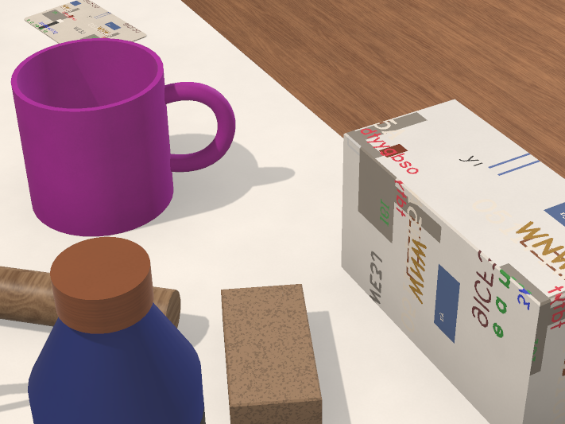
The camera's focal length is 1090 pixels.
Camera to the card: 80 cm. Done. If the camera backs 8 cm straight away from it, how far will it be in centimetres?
That comes to 88 cm.

